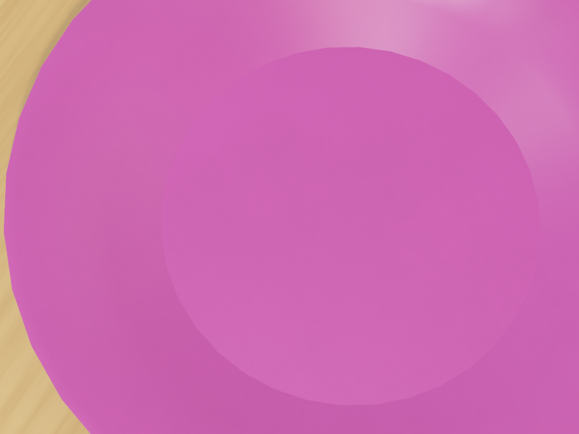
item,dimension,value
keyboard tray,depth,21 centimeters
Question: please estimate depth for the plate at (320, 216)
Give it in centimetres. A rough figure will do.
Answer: 38

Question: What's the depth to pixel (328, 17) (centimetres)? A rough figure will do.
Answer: 40

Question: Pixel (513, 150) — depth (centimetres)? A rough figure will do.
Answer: 39

